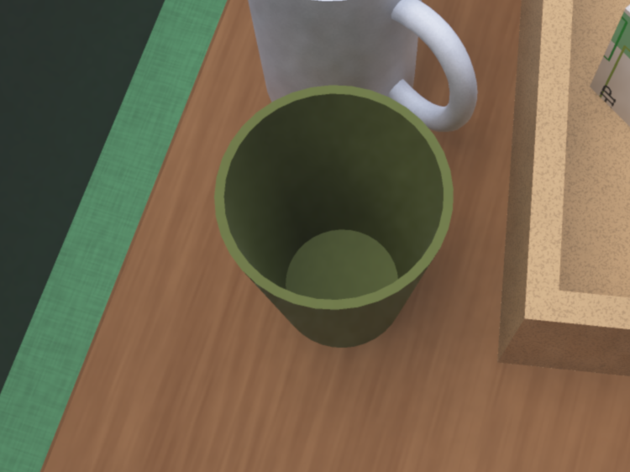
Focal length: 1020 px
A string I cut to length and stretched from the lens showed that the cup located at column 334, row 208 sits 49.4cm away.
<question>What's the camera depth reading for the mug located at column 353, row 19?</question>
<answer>about 42.1cm</answer>
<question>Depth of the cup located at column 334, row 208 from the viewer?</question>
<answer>49.4cm</answer>
